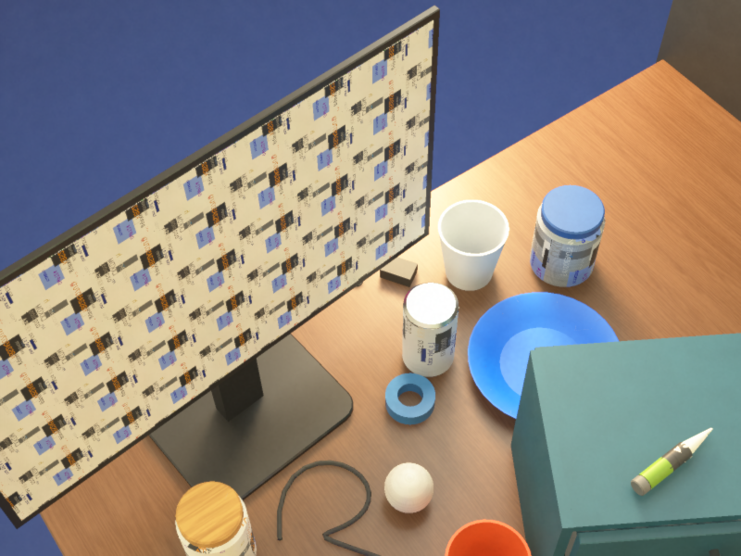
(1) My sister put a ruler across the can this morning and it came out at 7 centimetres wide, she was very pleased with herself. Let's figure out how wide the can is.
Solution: 7 centimetres.
